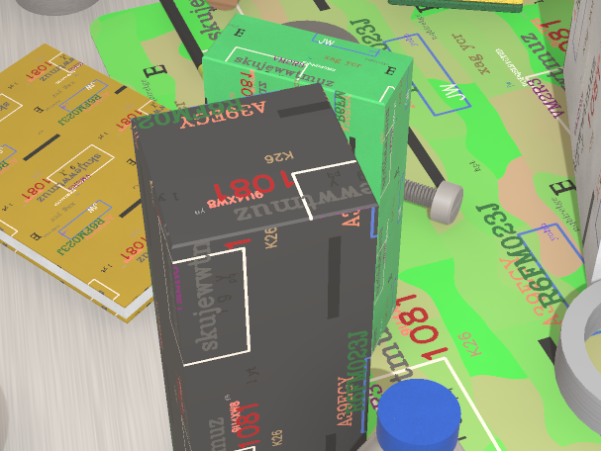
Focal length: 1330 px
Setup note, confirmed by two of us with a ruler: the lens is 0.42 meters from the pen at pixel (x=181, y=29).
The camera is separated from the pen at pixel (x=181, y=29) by 0.42 meters.
